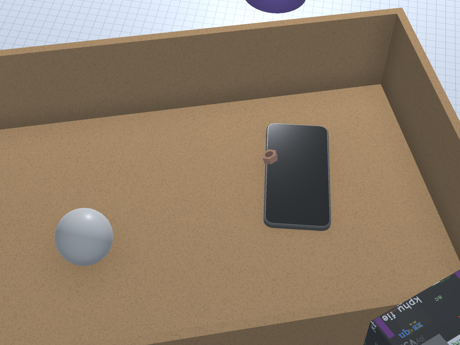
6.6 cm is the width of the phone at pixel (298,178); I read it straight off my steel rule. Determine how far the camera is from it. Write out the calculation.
True span = 6.6 cm (as stated)
Endpoints: (265, 176), (329, 178)
Apparent span = sqrt((329 - 265)**2 + (178 - 176)**2) = 64 px
Focal length ~ 900 px
Distance from the camera = focal length * true span / apparent span = 900 * 6.6 / 64 = 92.8 cm
